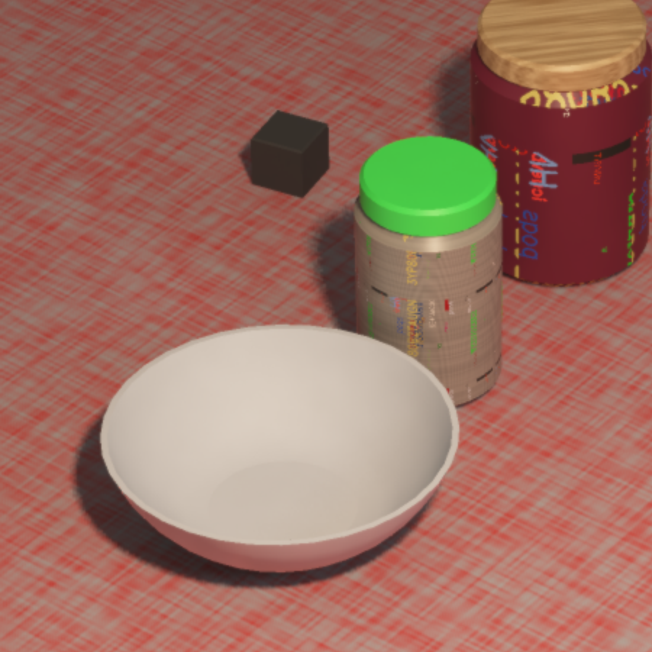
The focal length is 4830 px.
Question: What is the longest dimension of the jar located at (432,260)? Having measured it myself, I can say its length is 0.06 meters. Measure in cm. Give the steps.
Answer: Physical size ≈ 6.0 cm (from the question)
There's nothing to calculate: the length is 6.0 cm.
